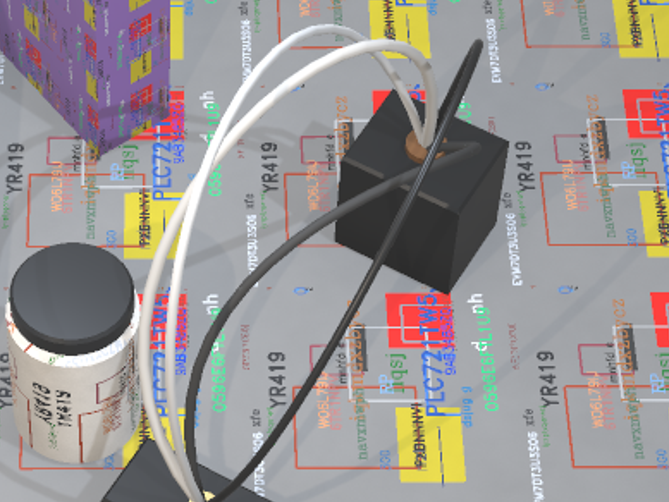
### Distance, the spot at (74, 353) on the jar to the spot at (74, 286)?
4 centimeters

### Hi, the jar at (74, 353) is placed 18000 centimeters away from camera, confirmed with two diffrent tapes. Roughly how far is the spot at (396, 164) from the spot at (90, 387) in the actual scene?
24 centimeters

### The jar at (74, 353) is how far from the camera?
It looks closer to 149 centimeters, so I'd double-check that 18000 centimeters.

